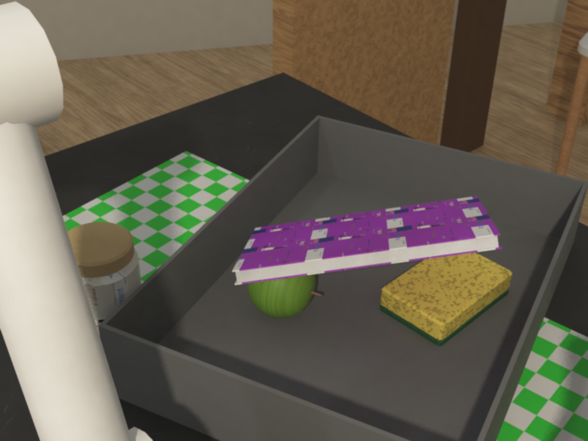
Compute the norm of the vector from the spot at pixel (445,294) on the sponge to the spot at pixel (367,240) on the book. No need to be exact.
12 cm.

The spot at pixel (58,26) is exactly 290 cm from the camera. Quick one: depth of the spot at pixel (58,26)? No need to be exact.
290 cm.

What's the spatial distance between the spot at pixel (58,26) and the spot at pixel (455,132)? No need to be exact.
142 cm.

